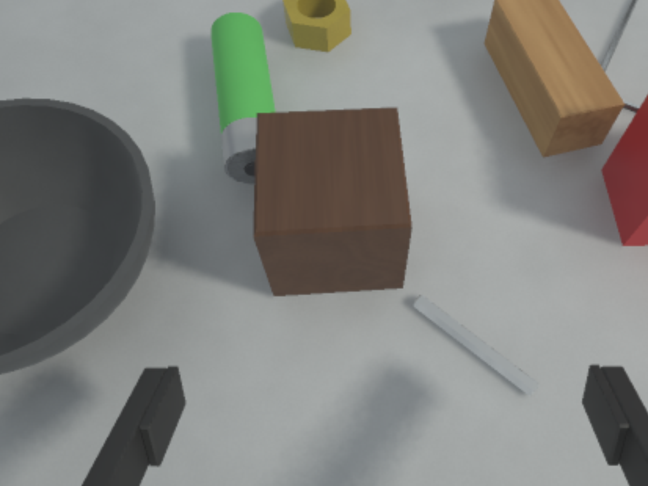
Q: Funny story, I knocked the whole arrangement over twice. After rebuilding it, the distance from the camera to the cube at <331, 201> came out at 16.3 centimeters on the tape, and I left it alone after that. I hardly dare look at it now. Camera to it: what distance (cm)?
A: 16.3 cm
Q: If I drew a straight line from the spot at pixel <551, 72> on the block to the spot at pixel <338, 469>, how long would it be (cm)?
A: Approx. 15.6 cm
